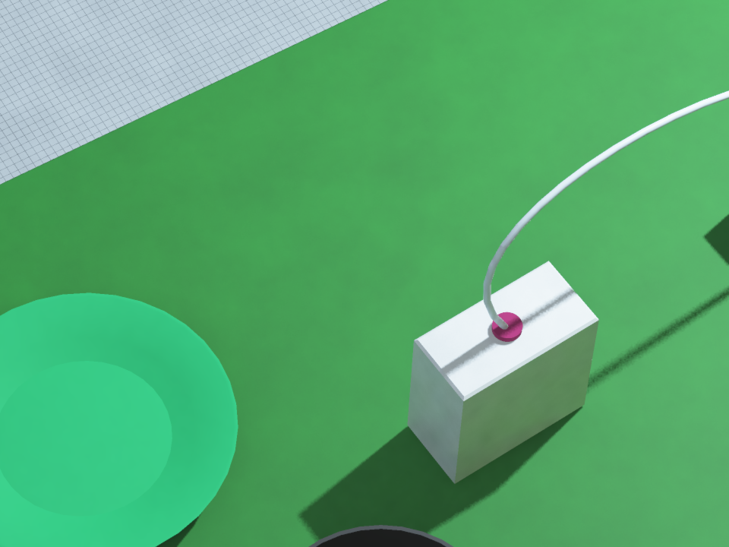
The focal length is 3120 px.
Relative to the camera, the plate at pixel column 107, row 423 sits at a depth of 2.32m.
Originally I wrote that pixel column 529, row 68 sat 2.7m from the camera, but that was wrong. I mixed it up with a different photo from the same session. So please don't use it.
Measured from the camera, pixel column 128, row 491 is 2.29m away.
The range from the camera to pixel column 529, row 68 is 2.51m.
